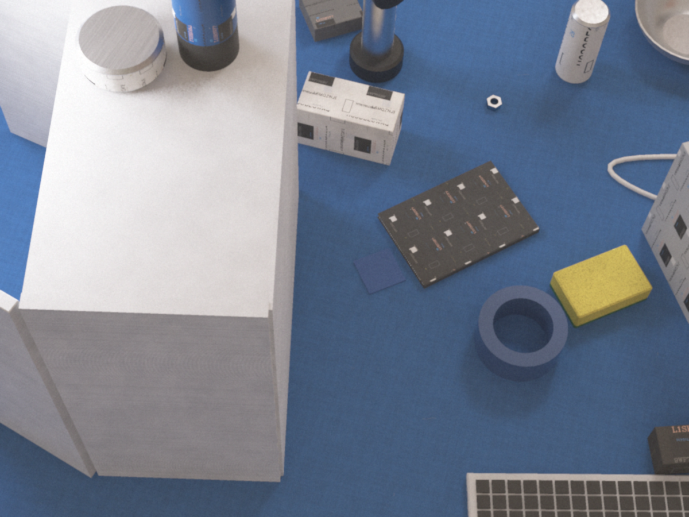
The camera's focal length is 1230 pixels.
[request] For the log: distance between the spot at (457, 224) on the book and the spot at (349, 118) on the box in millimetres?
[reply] 203
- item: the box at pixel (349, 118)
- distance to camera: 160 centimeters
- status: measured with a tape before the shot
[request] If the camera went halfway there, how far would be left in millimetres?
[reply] 800
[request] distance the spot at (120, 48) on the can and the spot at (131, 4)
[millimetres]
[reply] 88
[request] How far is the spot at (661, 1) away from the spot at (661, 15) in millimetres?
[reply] 21
